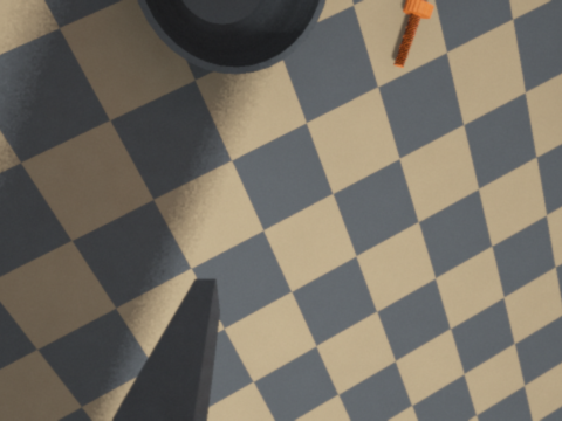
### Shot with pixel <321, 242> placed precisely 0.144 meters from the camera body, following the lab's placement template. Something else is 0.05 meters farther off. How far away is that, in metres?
Going by the figure you gave, it's 0.194 meters.

